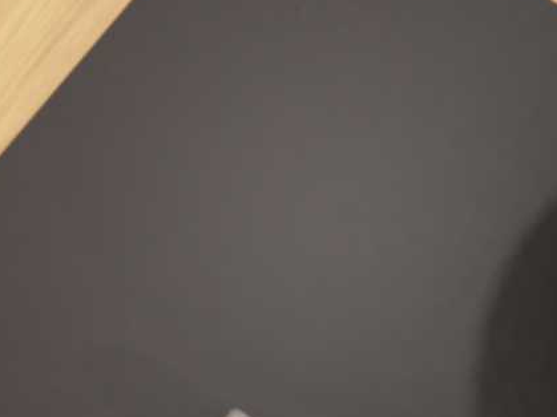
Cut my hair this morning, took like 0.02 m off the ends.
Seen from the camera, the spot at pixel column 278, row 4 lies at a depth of 0.2 m.
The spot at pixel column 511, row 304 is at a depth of 0.18 m.
